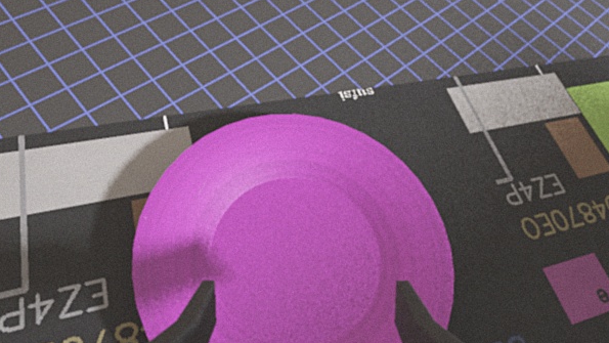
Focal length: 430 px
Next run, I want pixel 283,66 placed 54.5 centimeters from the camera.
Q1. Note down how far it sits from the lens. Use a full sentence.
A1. Along the camera's viewing axis, pixel 283,66 is 30.6 centimeters out.

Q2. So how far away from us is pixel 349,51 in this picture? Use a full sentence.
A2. Pixel 349,51 is at a depth of 32.4 centimeters.

